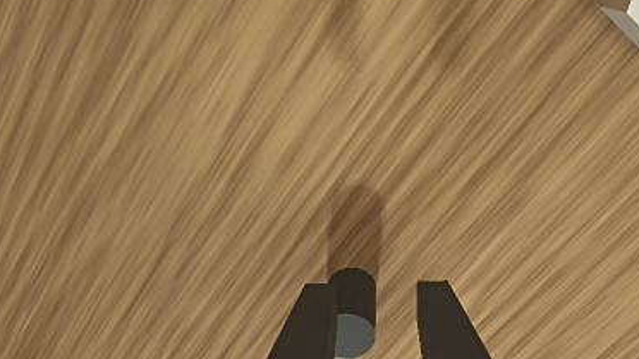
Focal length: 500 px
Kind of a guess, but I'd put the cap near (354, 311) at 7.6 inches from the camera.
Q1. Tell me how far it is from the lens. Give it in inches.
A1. 5.6 inches

